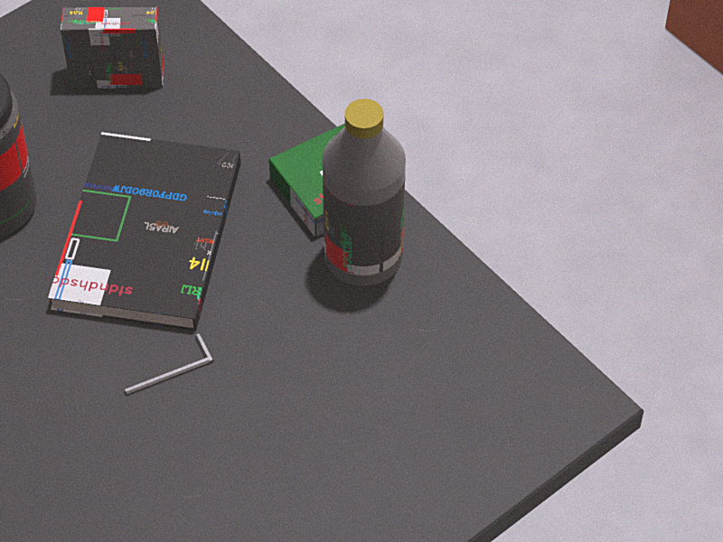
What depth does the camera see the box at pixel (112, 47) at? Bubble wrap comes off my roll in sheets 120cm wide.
Along the camera's viewing axis, the box at pixel (112, 47) is 174cm out.
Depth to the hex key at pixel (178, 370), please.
The z-distance from the camera to the hex key at pixel (178, 370) is 160cm.
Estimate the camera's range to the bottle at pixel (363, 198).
The distance between the lens and the bottle at pixel (363, 198) is 156cm.
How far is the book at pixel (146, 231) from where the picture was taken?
The distance from the camera to the book at pixel (146, 231) is 167cm.
